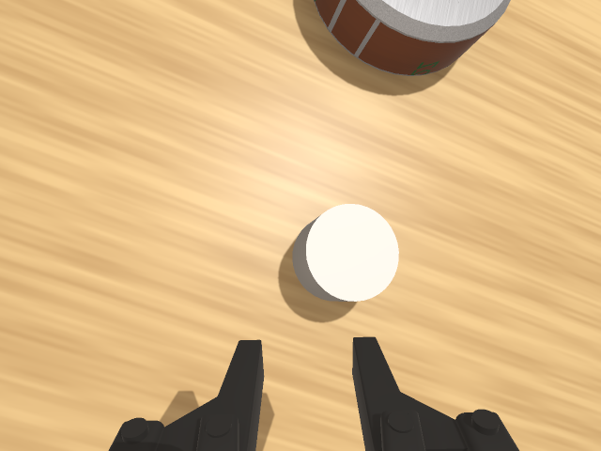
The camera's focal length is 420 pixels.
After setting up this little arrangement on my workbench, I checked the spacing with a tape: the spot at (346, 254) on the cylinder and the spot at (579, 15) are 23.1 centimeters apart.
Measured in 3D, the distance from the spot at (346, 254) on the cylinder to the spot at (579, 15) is 23.1 centimeters.
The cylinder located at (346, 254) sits 17.7 centimeters from the camera.
